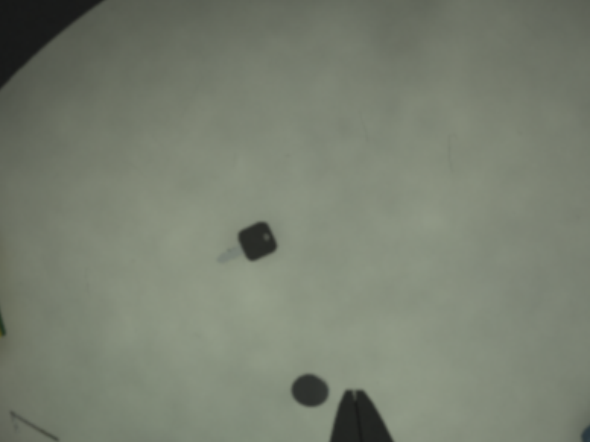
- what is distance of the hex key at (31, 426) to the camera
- 24.1 cm
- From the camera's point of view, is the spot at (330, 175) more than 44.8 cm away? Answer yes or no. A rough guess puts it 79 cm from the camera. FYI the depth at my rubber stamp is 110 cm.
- no
